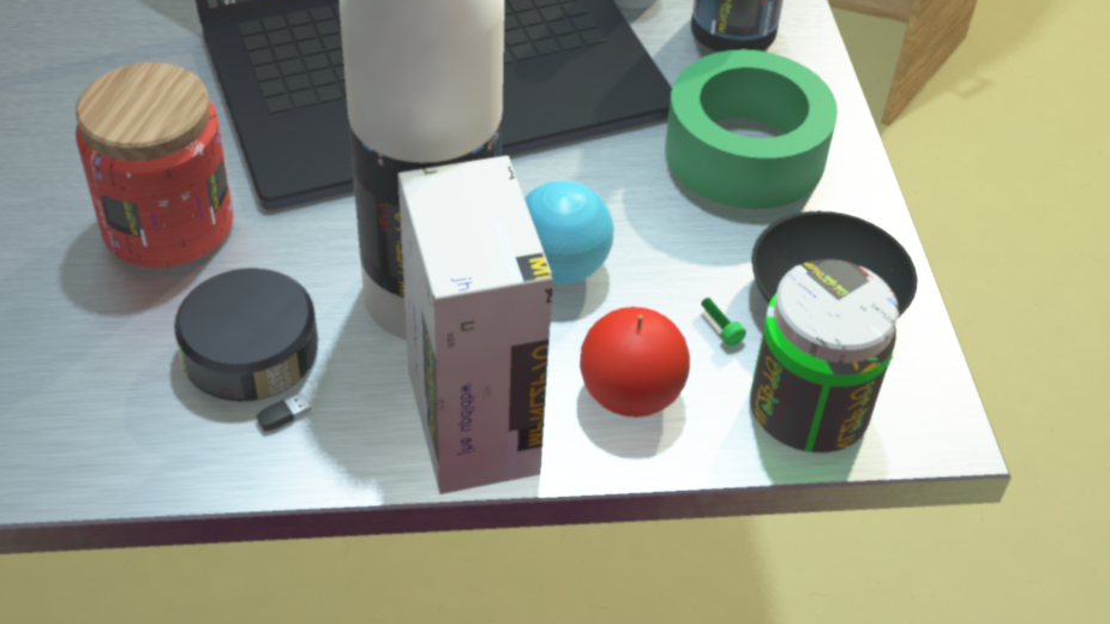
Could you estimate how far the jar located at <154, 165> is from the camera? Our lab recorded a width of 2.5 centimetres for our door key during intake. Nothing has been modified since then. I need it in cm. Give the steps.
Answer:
Physical size ≈ 8.7 cm
Edge pixels: (86, 181), (222, 147)
Size in the image = √((222 − 86)² + (181 − 147)²) = 140 px
Focal length ≈ 1420 px
Distance from the camera = focal length × physical size / size in the image = 1420 × 8.7 / 140 = 88.2 cm
